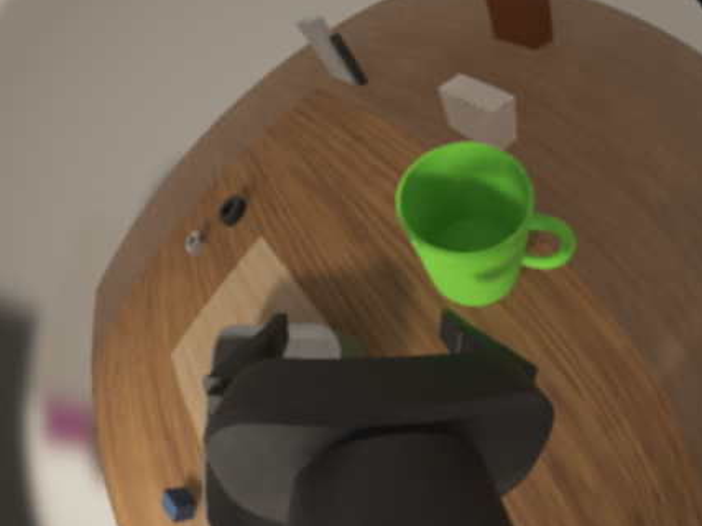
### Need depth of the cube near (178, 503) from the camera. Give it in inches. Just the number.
9.4

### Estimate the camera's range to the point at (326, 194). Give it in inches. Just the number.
14.4

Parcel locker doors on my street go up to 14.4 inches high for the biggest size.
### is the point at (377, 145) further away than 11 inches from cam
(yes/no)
Yes

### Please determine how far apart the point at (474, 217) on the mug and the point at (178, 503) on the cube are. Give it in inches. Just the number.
20.8

